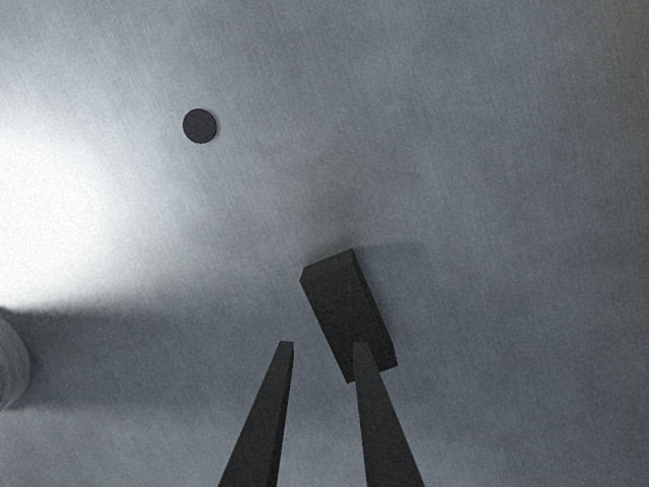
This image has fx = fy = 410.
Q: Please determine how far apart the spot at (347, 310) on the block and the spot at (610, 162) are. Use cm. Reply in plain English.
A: Taking depth into account, the spot at (347, 310) on the block and the spot at (610, 162) are 18.8 centimetres apart.
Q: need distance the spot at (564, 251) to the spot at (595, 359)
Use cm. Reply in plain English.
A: Between the spot at (564, 251) and the spot at (595, 359), the distance is 8.5 centimetres.
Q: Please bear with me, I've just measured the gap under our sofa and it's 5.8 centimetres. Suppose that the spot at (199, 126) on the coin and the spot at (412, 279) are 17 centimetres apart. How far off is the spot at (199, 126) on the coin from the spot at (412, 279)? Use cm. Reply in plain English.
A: The vector from the spot at (199, 126) on the coin to the spot at (412, 279) has a length of 17 centimetres.
